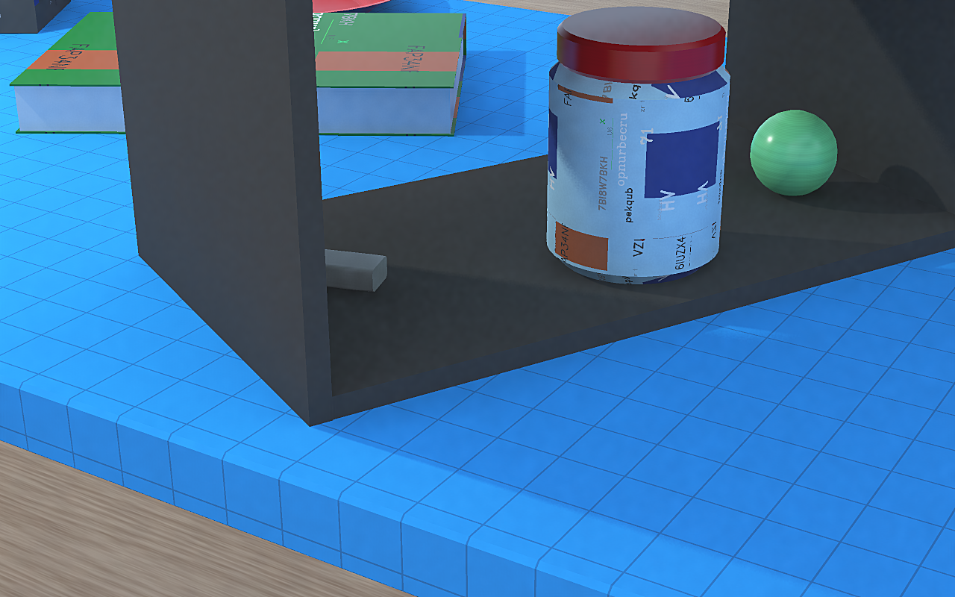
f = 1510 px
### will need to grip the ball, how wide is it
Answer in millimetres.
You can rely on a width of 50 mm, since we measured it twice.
50 mm

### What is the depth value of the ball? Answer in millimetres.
879 mm

